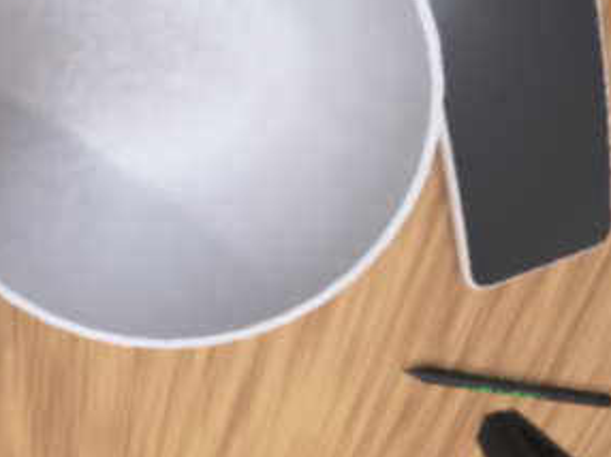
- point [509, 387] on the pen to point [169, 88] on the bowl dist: 197 mm
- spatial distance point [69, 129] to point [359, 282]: 121 mm
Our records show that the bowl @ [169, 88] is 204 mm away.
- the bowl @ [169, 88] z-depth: 204 mm
